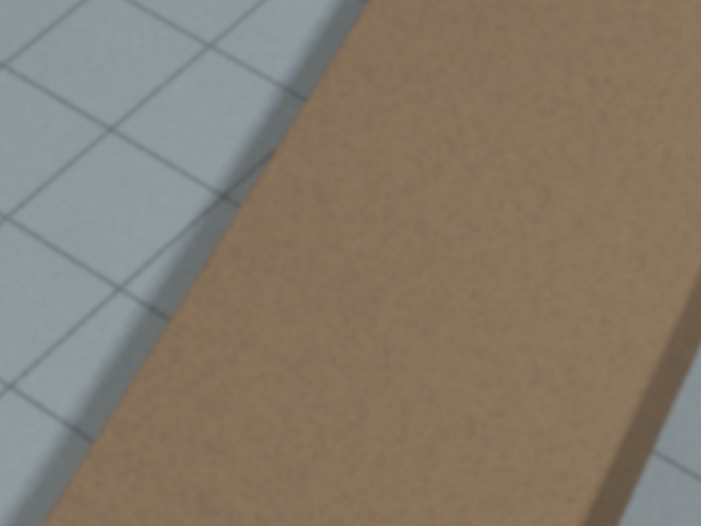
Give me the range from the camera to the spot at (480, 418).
roughly 577 millimeters
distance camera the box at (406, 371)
roughly 585 millimeters
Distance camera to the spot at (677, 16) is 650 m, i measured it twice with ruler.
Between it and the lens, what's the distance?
I think there's been a mix-up: it looks like 651 millimeters, not 650 m.
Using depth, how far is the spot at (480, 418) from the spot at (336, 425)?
roughly 29 millimeters
